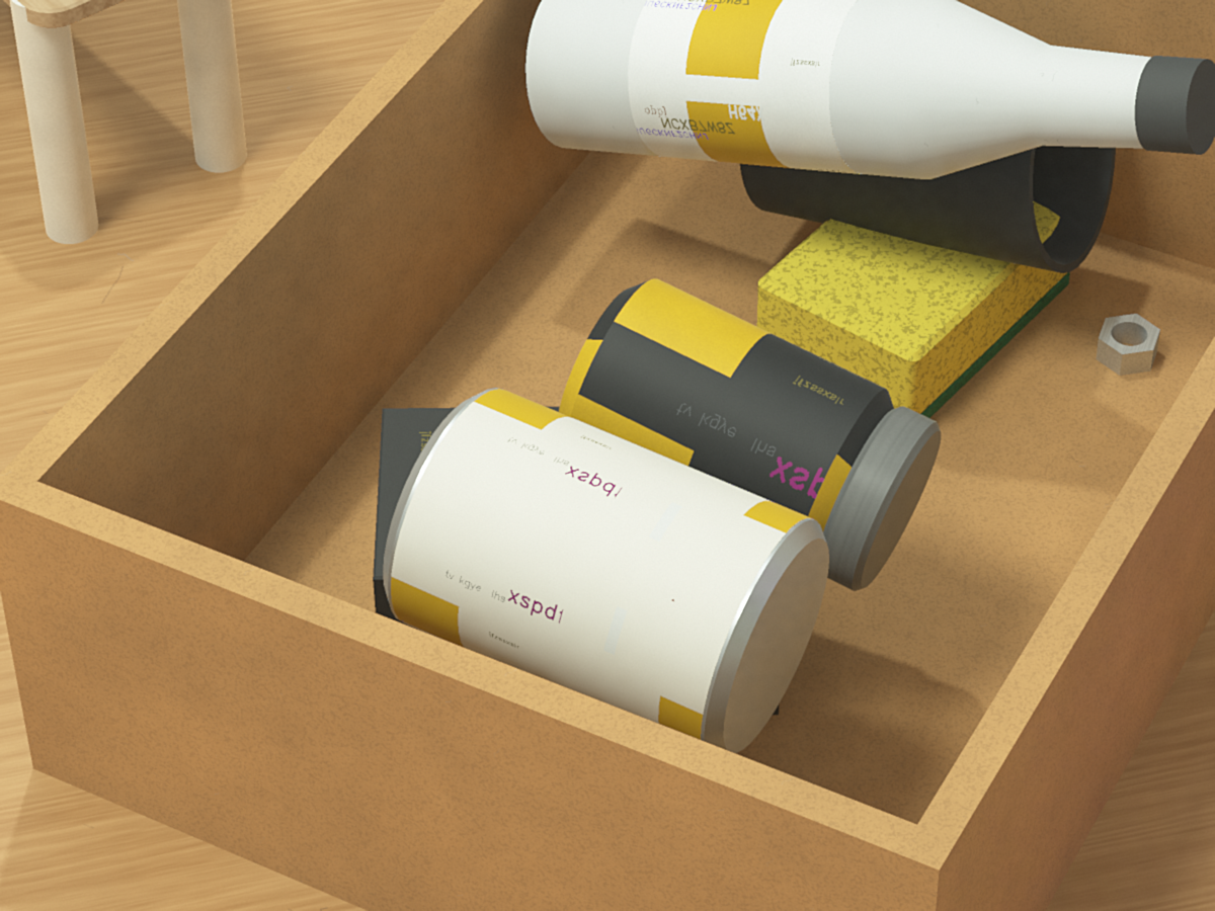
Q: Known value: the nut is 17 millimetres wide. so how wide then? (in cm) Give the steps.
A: Real size ≈ 1.7 cm (as stated)
No estimate is needed, so the answer is 1.7 cm.
